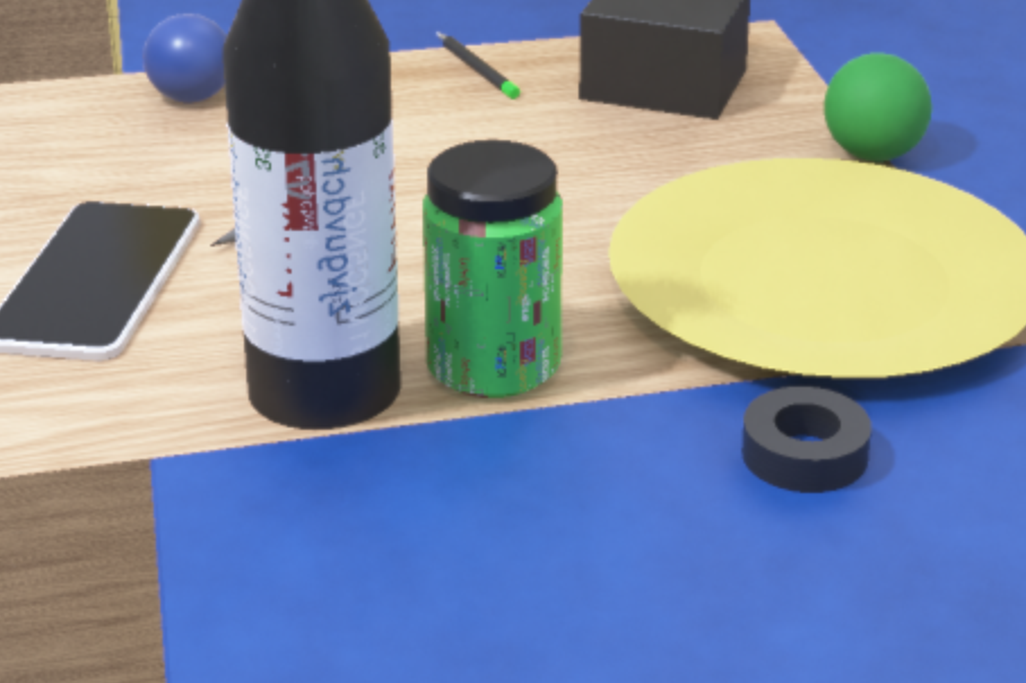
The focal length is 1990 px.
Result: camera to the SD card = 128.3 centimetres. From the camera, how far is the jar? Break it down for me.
True size ≈ 12.6 cm
Endpoints: (492, 141), (492, 396)
Size in pixels = 396 − 141 = 255 px
Distance from the camera = focal length × true size ÷ size in pixels = 1990 × 12.6 ÷ 255 = 98.3 cm
